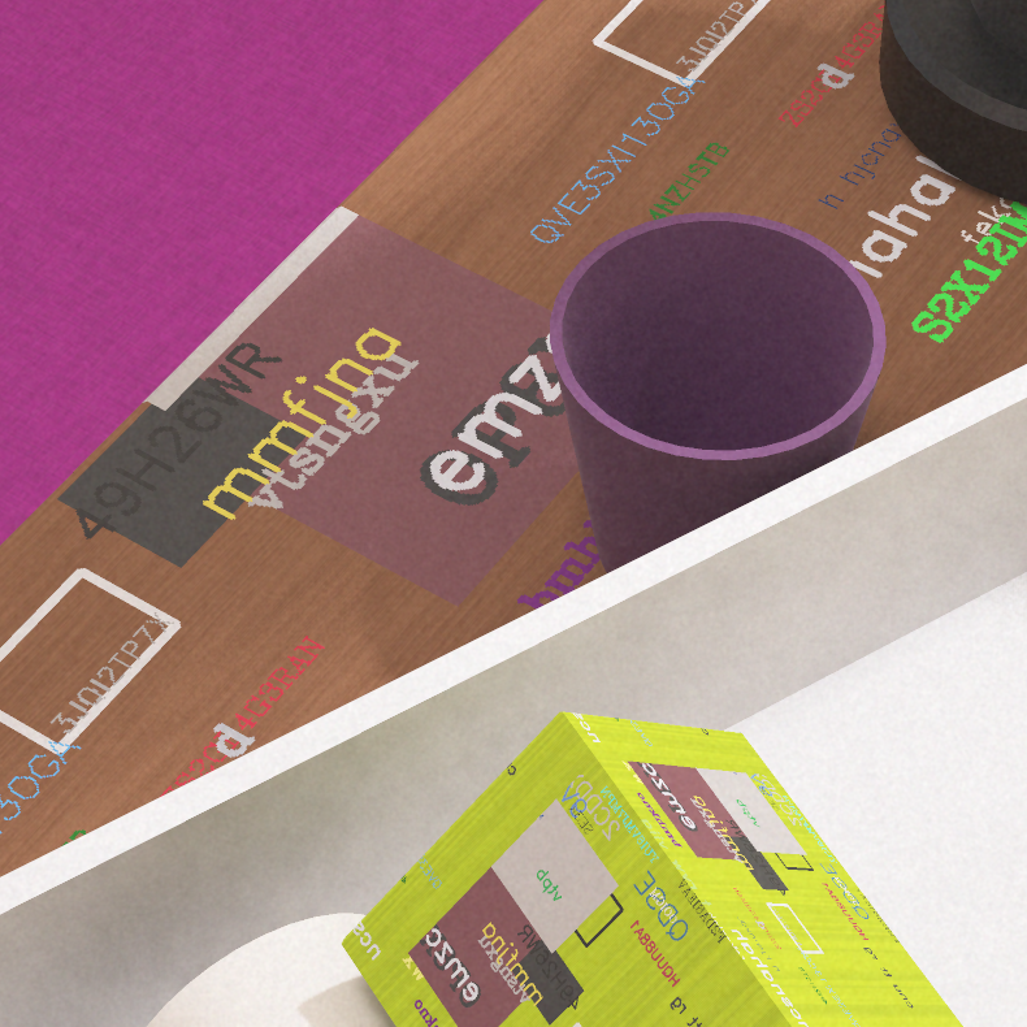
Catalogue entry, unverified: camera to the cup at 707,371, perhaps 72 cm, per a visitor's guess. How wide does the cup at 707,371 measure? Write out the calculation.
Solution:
Depth ≈ 93.1 cm
Opposite edges: (570, 424), (863, 278)
Apparent size = sqrt((863 - 570)^2 + (424 - 278)^2) = 327 px
Focal length ≈ 3860 px
True size = depth * apparent size / focal length = 93.1 * 327 / 3860 = 7.9 cm
